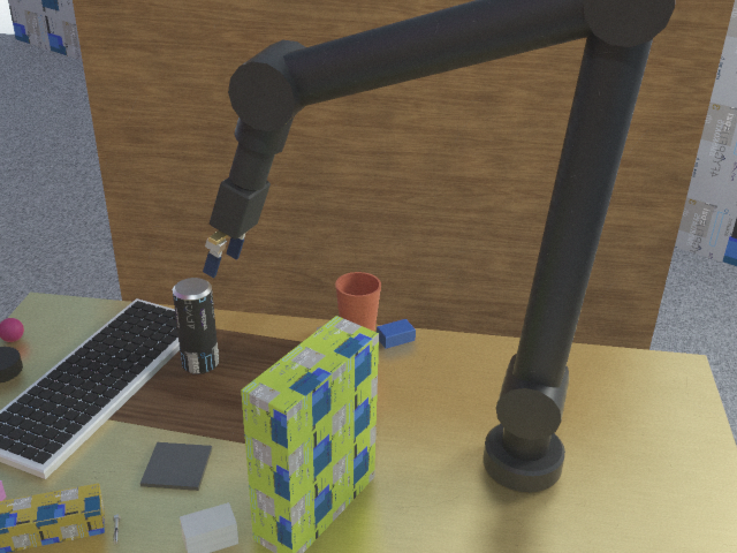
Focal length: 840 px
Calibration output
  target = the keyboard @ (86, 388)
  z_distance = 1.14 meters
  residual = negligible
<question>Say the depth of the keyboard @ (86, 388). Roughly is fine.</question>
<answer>1.14 meters.</answer>
